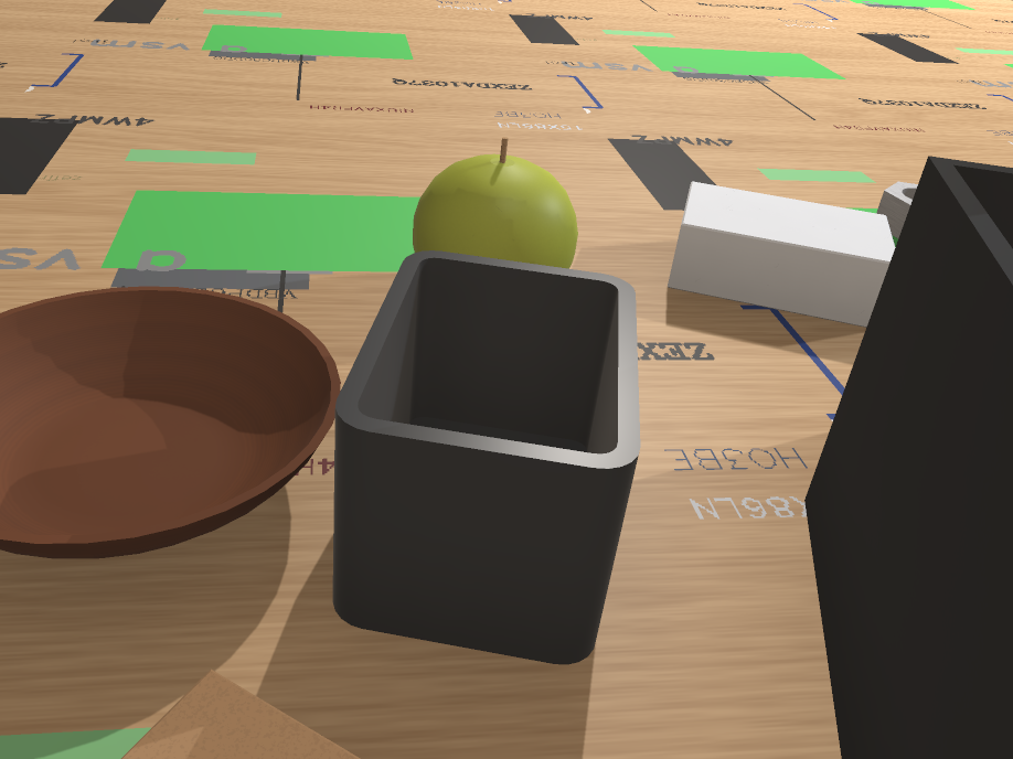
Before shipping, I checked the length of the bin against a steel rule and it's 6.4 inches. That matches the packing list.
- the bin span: 6.4 inches
